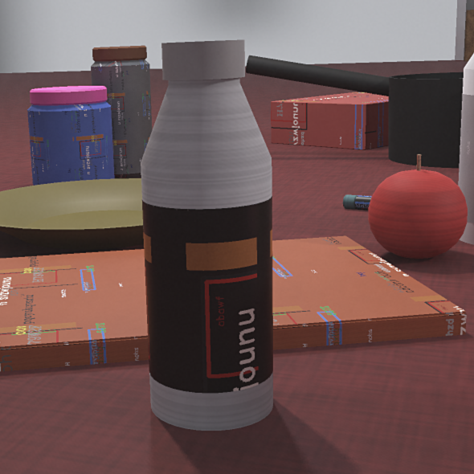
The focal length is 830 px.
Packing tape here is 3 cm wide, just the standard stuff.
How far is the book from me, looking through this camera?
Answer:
41.8 cm
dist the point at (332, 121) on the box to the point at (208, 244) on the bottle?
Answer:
85.1 cm
